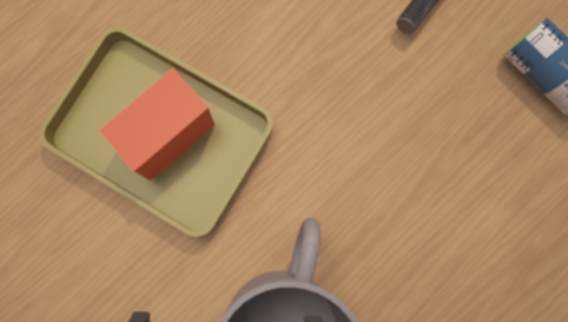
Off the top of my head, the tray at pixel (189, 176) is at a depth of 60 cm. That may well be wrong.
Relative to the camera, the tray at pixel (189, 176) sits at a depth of 30.5 cm.
